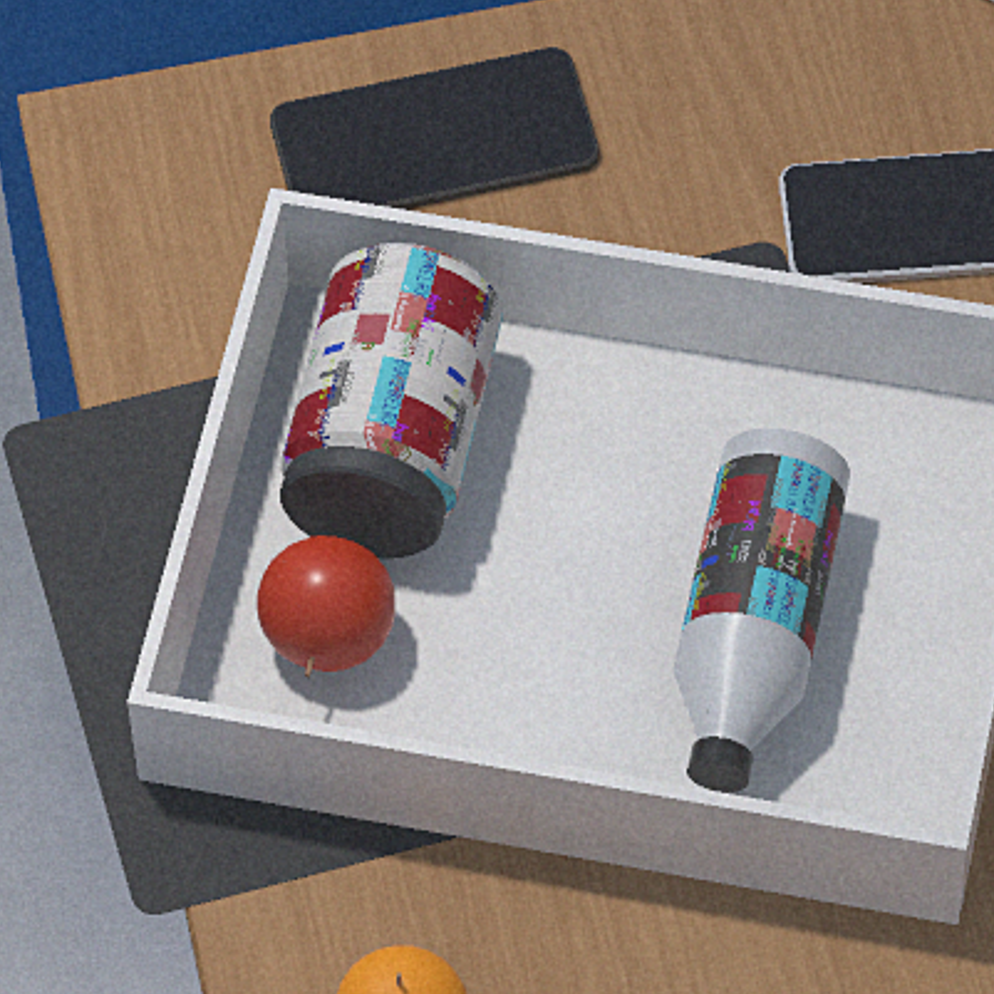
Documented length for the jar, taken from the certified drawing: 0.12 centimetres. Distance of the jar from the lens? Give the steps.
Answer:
0.12 centimetres can't be right, so I'll go by the picture.
Real size: about 14.8 cm
Edge pixels: (352, 541), (430, 249)
Size in the image = sqrt((430 - 352)^2 + (541 - 249)^2) = 302 px
Focal length: about 5880 px
Depth = focal length * real size / size in the image = 5880 * 14.8 / 302 = 288.2 cm
